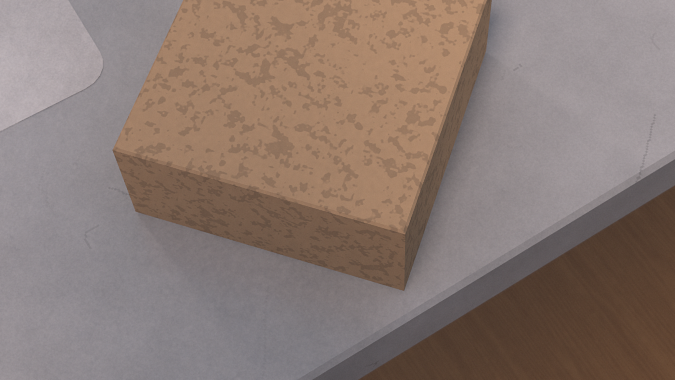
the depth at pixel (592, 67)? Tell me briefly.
Estimated at 18.8 in.
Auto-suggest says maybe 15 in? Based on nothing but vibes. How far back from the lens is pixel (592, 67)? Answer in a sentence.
That's 18.8 in.
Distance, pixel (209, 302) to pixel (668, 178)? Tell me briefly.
Approximately 6.6 in.
